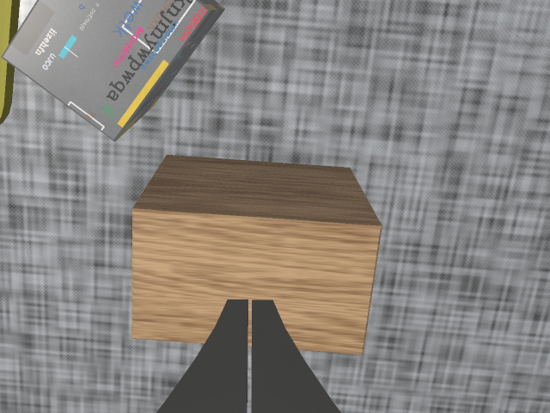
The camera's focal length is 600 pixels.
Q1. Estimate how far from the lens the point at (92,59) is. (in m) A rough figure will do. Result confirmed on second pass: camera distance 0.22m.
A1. 0.22m

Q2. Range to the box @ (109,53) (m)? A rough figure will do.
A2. about 0.22m

